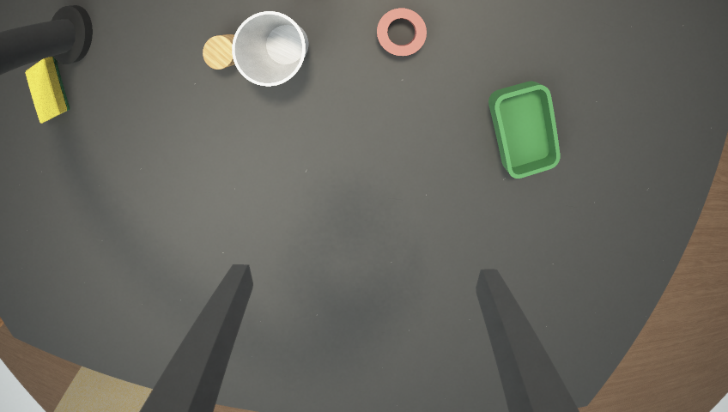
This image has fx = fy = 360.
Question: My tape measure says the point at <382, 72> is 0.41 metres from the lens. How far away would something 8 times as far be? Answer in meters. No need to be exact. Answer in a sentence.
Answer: It works out to 3.28 metres.

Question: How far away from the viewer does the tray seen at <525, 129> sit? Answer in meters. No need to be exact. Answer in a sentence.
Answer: The camera is 0.43 metres from the tray seen at <525, 129>.

